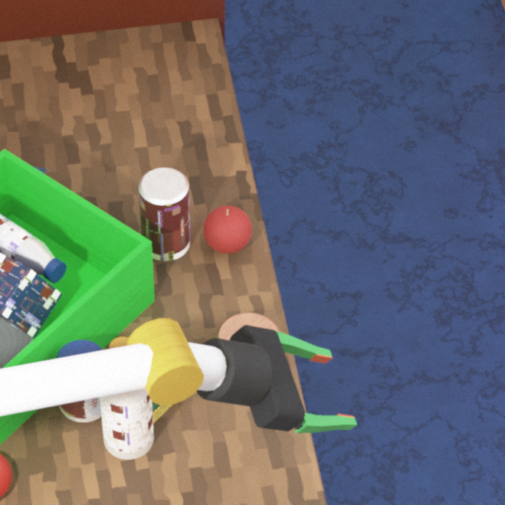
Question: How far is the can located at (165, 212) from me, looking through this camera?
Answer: It's 244cm away.

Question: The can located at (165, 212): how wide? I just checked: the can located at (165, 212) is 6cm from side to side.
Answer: 6cm, as you mentioned.

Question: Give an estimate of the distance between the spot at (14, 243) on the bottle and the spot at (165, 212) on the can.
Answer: It comes to 19cm.

